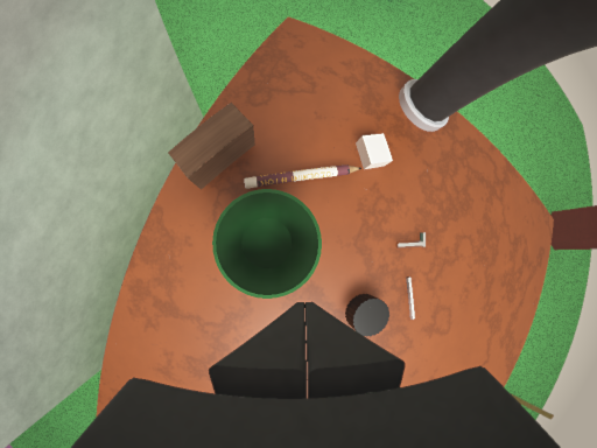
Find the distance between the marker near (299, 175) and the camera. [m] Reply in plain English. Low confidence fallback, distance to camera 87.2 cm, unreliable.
The camera is 0.272 m from the marker near (299, 175).

